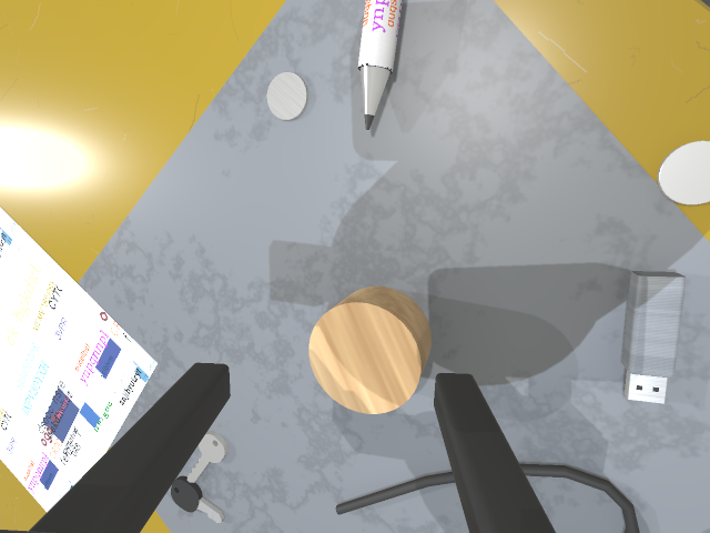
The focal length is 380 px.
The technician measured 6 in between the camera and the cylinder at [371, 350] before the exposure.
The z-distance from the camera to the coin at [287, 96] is 7 in.
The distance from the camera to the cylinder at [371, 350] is 6 in.
